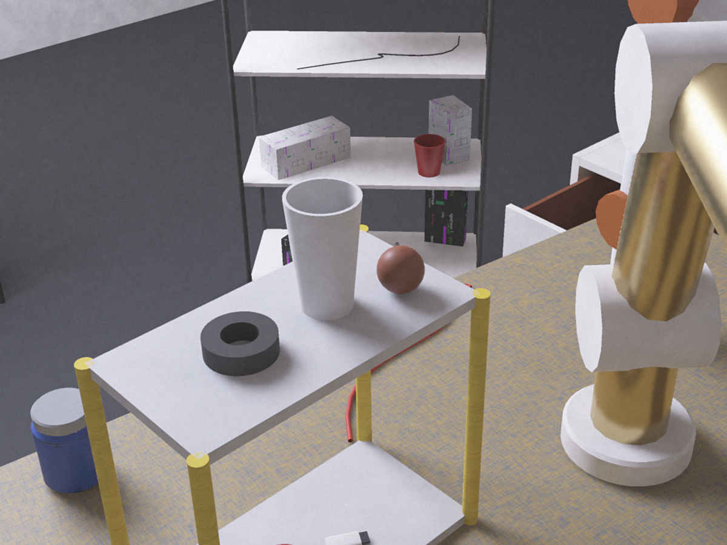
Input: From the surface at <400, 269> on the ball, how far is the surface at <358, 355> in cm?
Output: 9.2
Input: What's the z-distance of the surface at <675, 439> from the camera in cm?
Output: 114.6
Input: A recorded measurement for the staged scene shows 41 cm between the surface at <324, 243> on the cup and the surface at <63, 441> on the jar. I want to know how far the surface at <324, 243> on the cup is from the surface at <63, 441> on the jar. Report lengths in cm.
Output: 41
